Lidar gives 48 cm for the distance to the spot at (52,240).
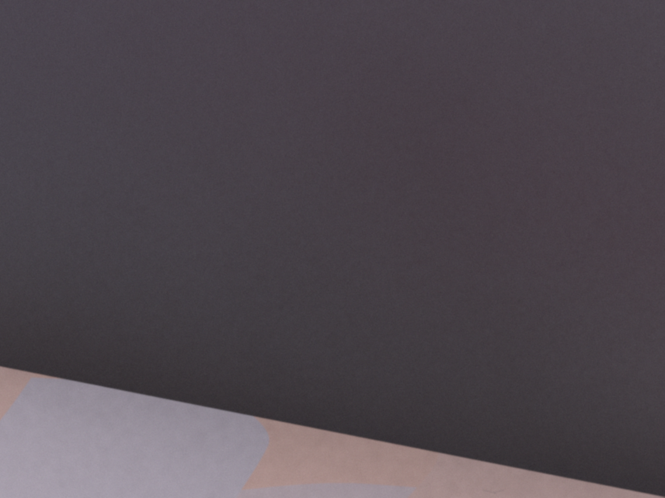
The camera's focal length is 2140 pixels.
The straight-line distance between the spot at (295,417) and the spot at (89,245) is 6 cm.
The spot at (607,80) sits 41 cm from the camera.
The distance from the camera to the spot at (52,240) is 48 cm.
